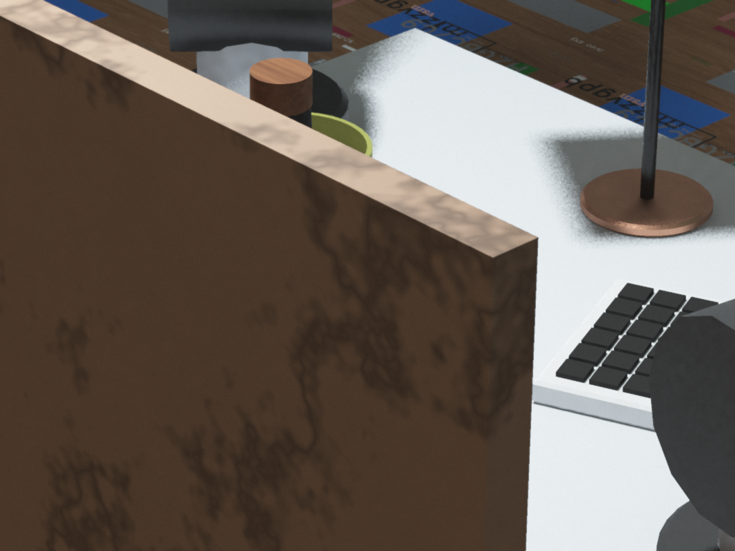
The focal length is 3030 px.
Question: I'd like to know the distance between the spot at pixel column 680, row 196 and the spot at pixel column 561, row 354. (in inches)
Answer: approximately 8.6 inches

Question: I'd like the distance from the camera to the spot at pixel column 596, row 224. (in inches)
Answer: approximately 71.3 inches

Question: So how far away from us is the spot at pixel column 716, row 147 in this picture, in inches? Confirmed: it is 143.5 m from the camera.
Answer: 143.5 m can't be right. It looks like about 143.5 inches.

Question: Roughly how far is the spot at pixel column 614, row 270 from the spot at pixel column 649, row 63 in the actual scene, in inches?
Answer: approximately 4.9 inches

